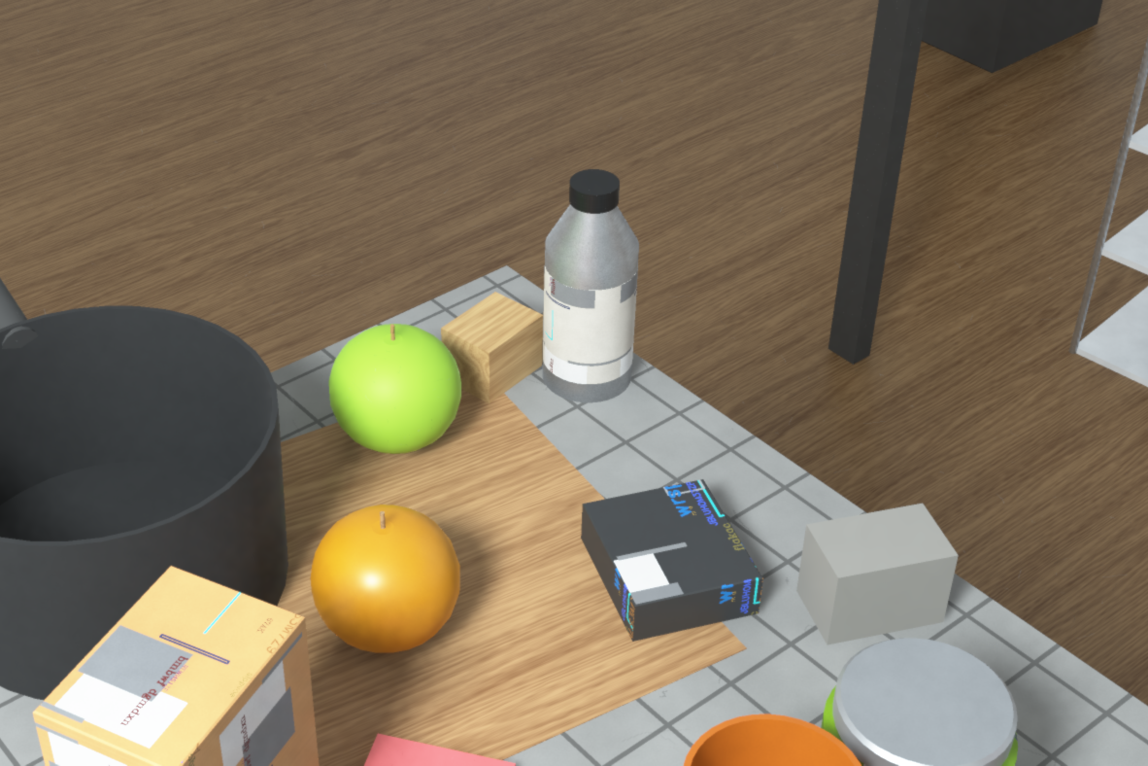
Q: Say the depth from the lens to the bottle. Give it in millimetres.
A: 1058
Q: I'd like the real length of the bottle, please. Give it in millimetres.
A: 152
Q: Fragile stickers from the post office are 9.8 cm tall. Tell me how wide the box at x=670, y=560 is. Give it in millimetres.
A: 80
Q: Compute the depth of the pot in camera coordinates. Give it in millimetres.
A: 1052
